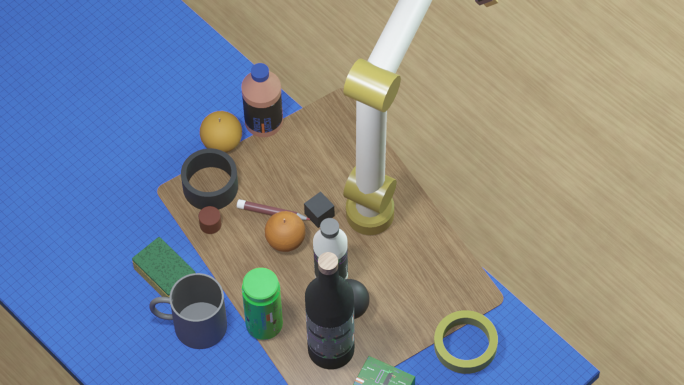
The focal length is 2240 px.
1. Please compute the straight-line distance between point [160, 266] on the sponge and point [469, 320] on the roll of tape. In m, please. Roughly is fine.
The vector from point [160, 266] on the sponge to point [469, 320] on the roll of tape has a length of 0.5 m.
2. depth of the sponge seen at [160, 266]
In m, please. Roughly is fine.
The sponge seen at [160, 266] has a depth from the camera of 3.7 m.
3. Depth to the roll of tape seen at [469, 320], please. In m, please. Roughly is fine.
The roll of tape seen at [469, 320] sits 3.6 m from the camera.
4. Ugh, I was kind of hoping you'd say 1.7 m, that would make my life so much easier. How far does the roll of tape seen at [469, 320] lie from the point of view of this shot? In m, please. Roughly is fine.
The range from the camera to the roll of tape seen at [469, 320] is 3.6 m.
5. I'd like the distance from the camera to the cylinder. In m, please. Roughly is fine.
The distance from the camera to the cylinder is 3.7 m.
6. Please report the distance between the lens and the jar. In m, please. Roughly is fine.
The distance between the lens and the jar is 3.5 m.
